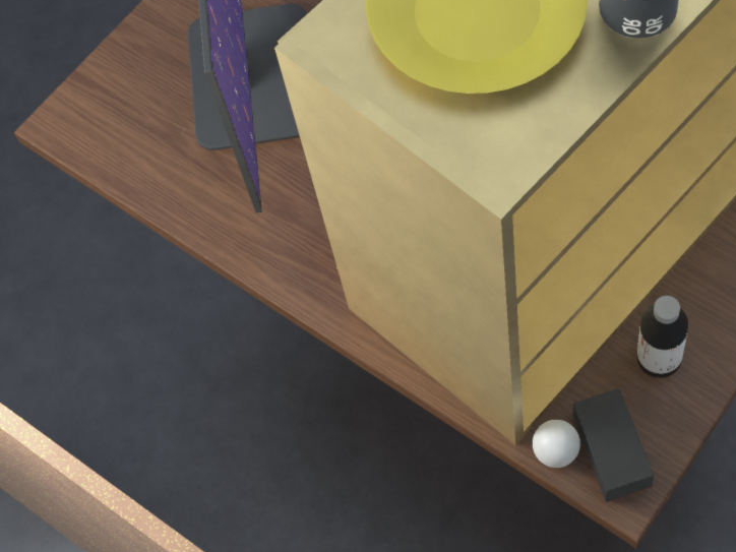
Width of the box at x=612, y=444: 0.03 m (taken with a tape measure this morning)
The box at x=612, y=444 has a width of 0.03 m.
